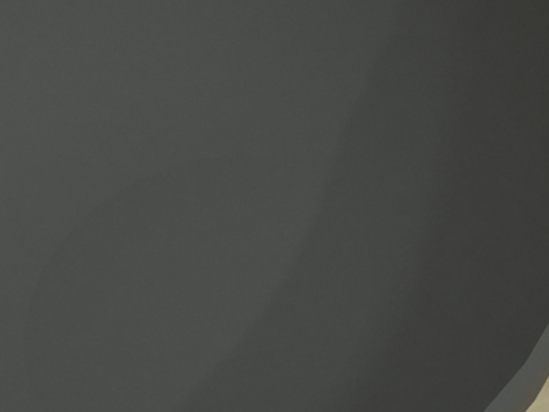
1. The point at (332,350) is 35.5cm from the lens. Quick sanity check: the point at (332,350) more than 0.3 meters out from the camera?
yep
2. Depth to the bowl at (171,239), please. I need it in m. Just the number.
0.392
